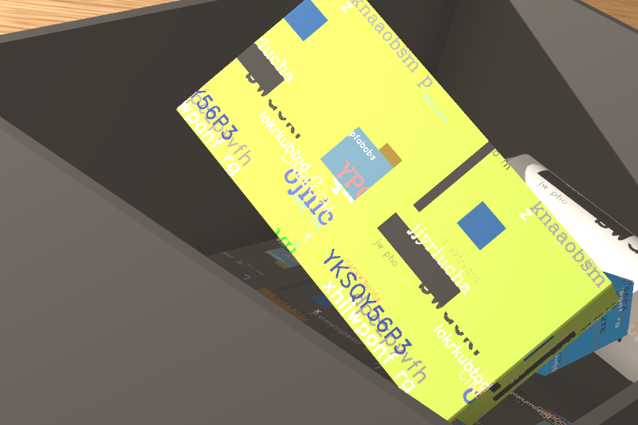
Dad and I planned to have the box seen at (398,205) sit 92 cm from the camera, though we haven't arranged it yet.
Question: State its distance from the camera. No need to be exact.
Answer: 68 cm

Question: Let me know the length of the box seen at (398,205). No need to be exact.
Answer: 18 cm

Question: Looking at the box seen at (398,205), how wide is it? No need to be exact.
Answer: 9 cm

